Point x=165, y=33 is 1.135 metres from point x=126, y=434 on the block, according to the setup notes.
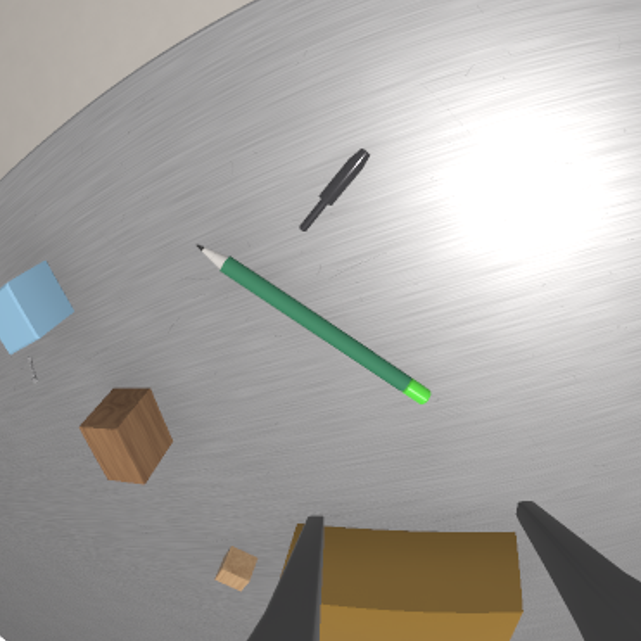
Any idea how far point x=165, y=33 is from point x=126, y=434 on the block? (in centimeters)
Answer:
113.5 cm
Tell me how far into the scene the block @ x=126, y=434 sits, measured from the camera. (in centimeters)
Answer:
31 cm
